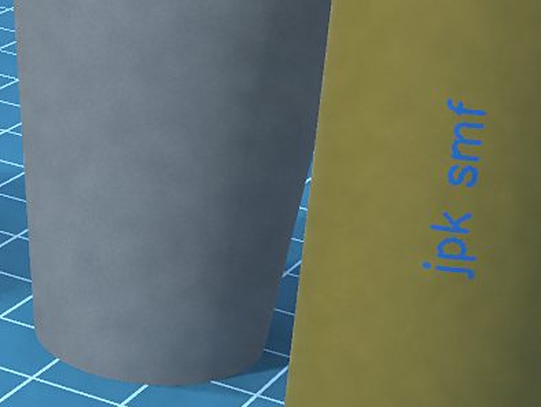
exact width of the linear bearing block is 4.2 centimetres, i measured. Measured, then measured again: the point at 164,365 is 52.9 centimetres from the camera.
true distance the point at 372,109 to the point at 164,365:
14 centimetres
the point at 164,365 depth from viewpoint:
52.9 centimetres
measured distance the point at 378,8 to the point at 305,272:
7 centimetres
